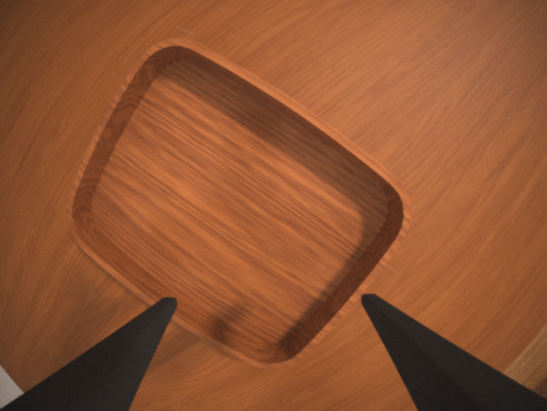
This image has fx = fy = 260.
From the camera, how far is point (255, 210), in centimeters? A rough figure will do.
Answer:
20 cm
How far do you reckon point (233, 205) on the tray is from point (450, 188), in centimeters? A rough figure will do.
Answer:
19 cm
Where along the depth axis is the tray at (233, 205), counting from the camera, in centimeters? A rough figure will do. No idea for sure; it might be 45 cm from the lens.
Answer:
20 cm
